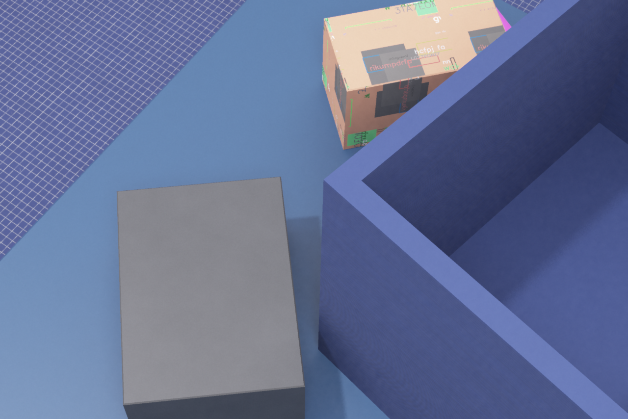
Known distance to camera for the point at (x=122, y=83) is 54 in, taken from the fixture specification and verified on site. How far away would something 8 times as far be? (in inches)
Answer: 432
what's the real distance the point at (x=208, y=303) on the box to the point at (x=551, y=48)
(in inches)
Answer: 8.1
